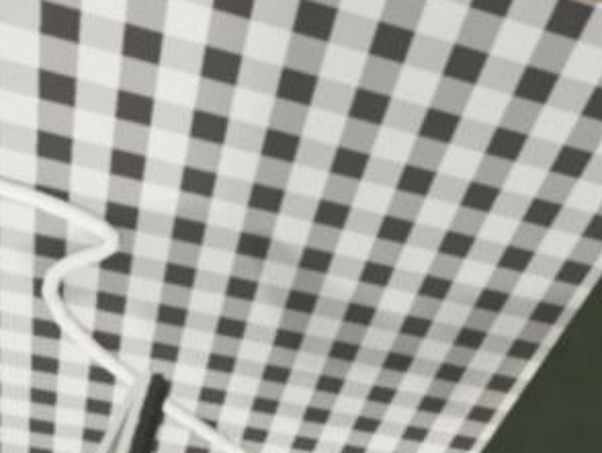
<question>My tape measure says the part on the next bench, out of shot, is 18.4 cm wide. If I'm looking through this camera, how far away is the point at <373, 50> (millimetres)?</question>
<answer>168 mm</answer>
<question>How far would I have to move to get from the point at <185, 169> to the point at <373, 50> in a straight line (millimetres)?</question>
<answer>56 mm</answer>
